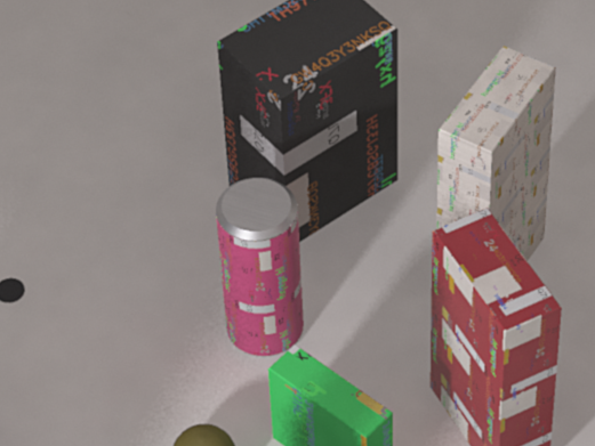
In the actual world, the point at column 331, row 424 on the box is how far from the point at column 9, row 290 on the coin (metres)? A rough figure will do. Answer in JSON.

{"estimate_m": 0.3}

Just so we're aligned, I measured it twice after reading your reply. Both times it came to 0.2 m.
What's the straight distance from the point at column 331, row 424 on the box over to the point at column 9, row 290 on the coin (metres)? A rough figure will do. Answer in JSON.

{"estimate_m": 0.2}

